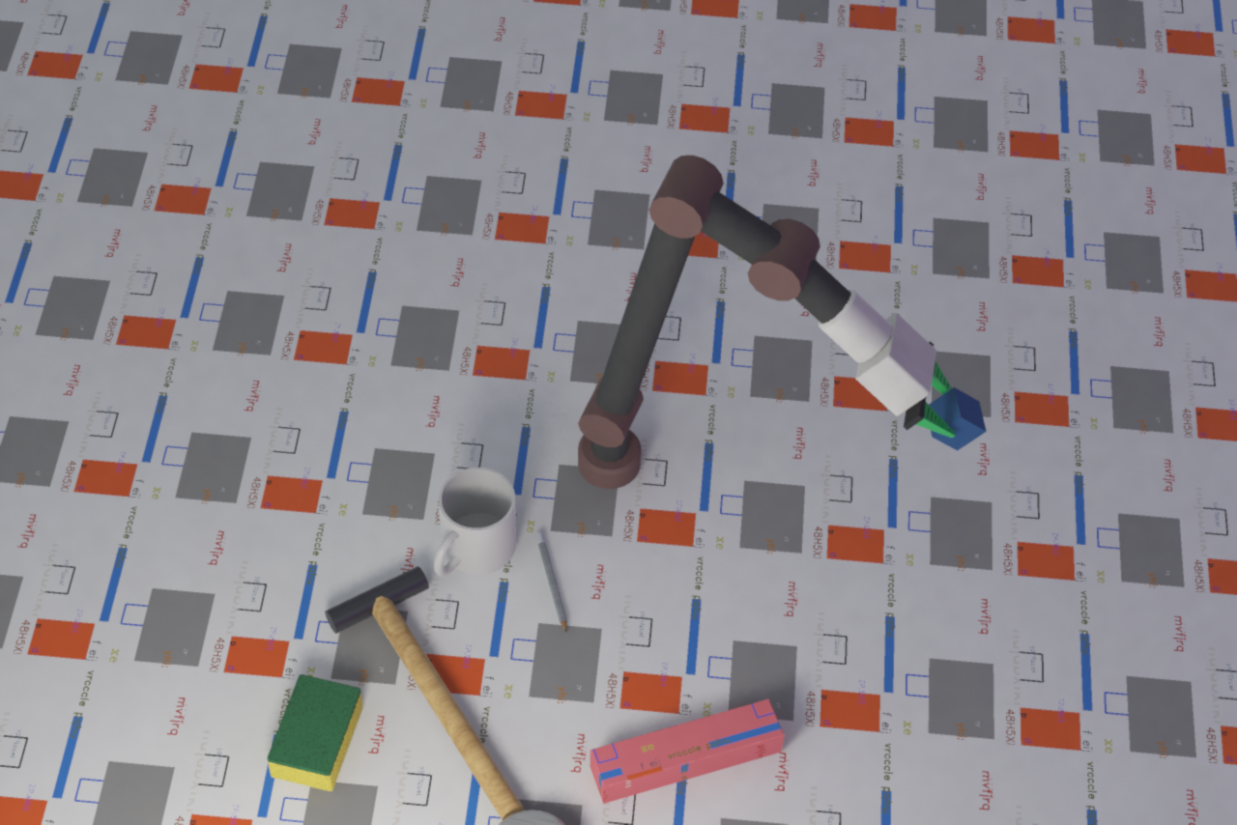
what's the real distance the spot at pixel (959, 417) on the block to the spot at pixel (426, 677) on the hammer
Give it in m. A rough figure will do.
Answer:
That's roughly 0.6 m.
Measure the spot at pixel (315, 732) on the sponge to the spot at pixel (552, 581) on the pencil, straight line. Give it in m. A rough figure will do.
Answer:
Looks like 0.3 m.
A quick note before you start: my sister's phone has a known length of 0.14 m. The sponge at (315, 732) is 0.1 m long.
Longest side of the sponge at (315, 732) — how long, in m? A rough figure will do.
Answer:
That's given as 0.1 m.
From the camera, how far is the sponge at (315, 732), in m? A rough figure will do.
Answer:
Depth: 2.1 m.
